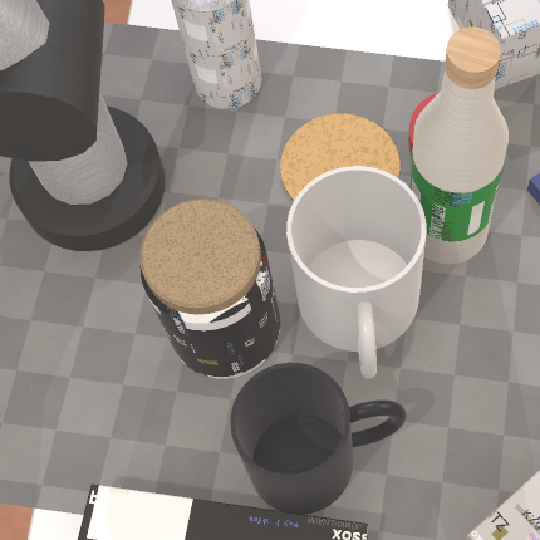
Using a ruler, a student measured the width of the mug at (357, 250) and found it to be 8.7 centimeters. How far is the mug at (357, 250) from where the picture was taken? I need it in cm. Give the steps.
Physical span ≈ 8.7 cm (from the question)
Opposite edges: (291, 264), (421, 278)
Span in pixels = √((421 - 291)² + (278 - 264)²) = 131 px
Focal length ≈ 1110 px
Distance = focal length · physical span / span in pixels = 1110 · 8.7 / 131 = 73.7 cm
